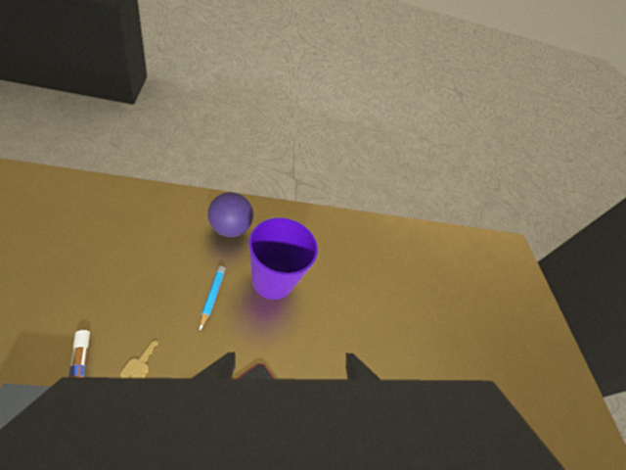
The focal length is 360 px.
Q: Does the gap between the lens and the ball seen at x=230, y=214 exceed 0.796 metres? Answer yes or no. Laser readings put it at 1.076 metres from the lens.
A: yes
